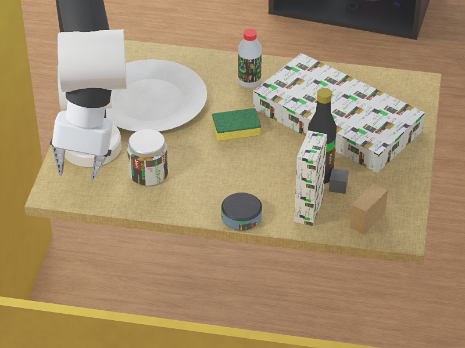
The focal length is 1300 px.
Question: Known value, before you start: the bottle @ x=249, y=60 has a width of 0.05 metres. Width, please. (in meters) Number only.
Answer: 0.05

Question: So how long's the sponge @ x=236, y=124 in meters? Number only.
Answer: 0.1

